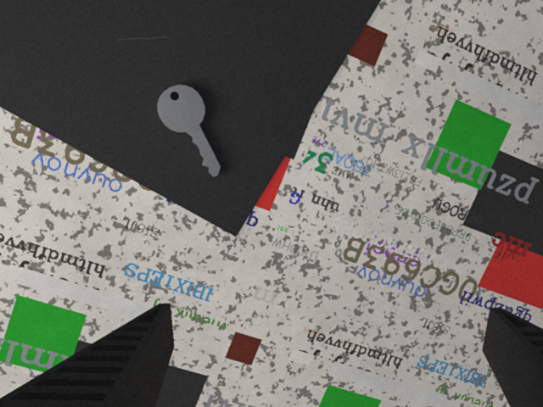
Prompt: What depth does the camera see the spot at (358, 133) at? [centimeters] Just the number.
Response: 22.4

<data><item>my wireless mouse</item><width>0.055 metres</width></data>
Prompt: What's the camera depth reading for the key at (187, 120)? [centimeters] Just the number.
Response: 21.2

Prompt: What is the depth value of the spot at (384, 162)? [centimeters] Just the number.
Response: 22.8

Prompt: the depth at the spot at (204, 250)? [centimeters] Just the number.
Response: 23

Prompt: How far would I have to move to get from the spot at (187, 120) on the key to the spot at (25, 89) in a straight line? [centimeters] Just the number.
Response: 7.1

